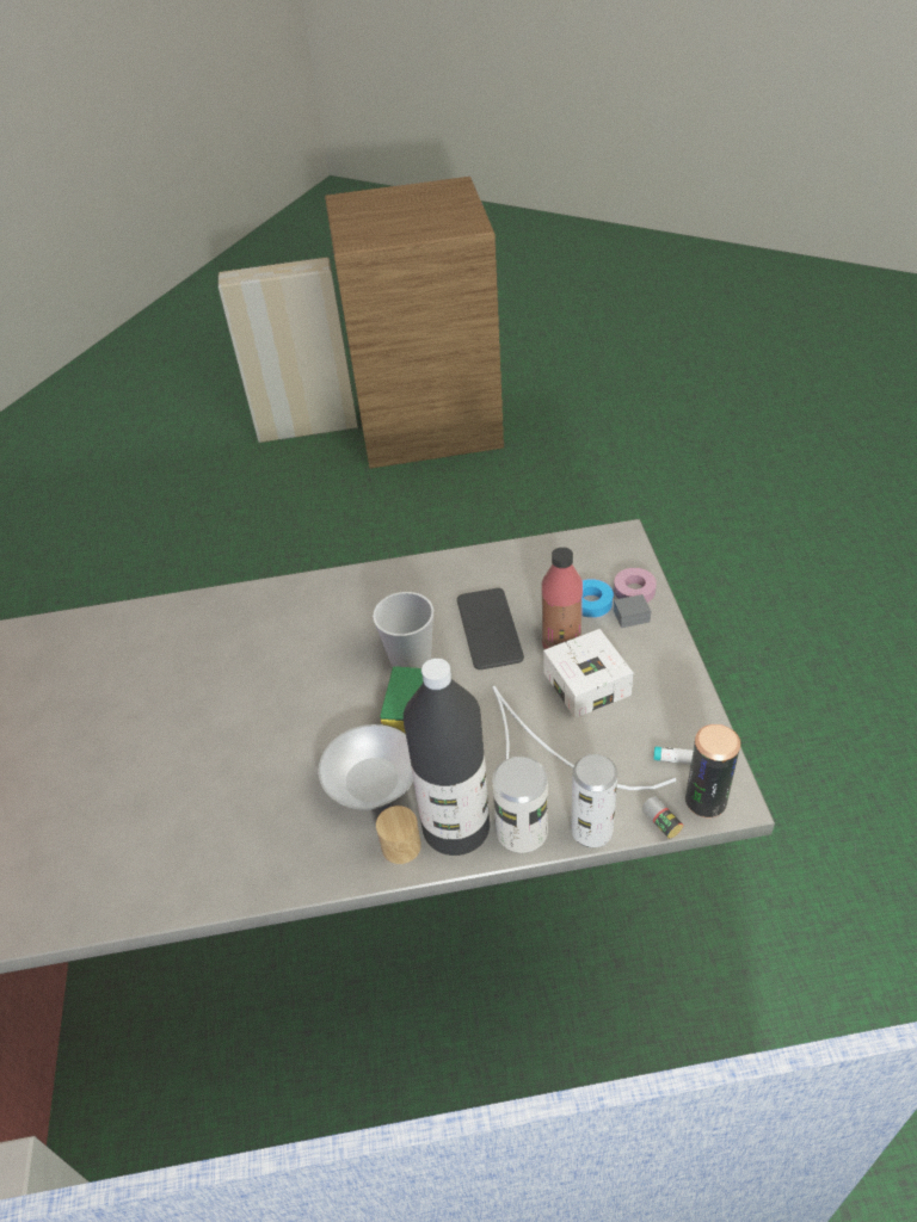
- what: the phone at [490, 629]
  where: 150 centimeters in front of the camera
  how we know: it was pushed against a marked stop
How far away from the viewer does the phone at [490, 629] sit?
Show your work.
Depth: about 150.0 cm (given)
So the depth is 150.0 cm.
